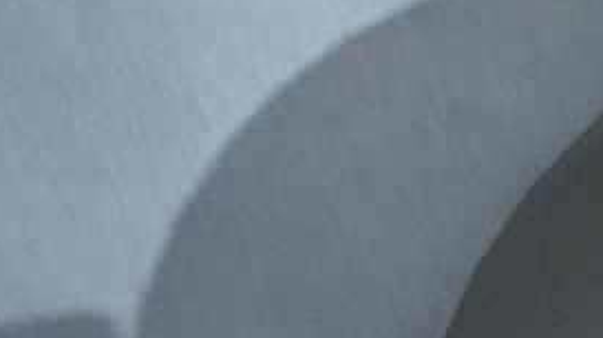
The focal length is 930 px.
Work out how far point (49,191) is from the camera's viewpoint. around 0.221 m
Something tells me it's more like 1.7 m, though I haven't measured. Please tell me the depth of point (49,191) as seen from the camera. around 0.221 m
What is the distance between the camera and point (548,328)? around 0.162 m
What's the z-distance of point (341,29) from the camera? around 0.206 m
